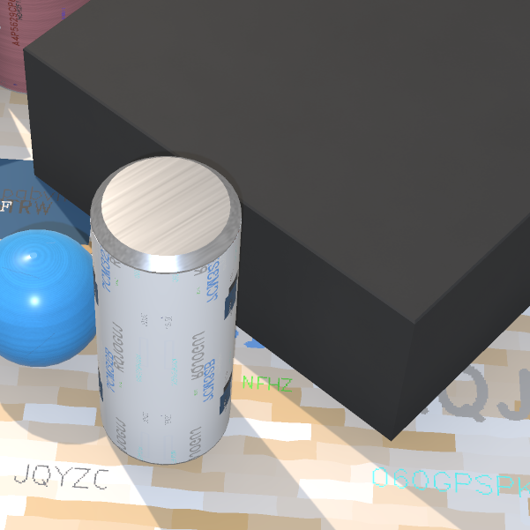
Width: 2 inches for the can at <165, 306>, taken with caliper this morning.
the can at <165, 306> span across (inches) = 2
